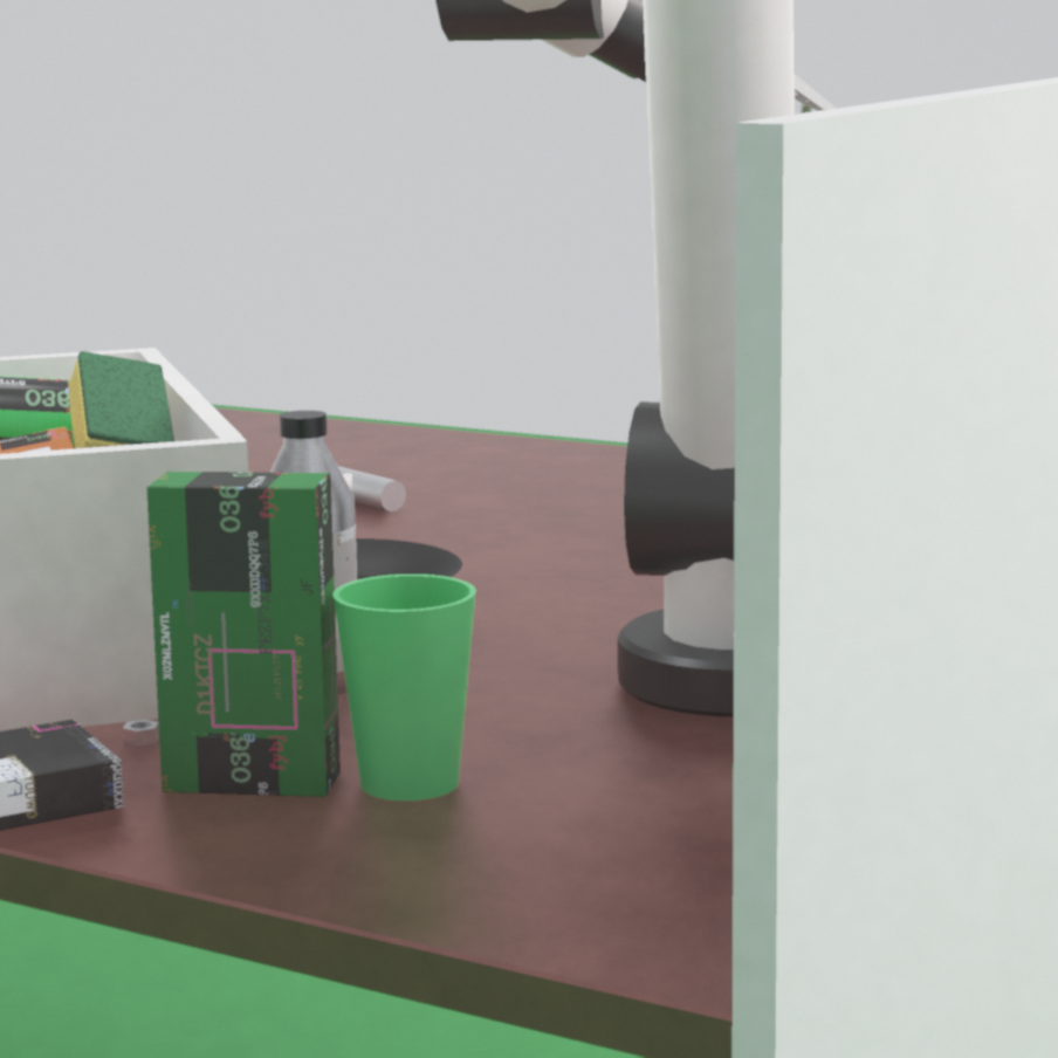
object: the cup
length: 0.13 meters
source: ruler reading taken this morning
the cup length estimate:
0.13 meters
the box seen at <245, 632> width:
0.1 meters
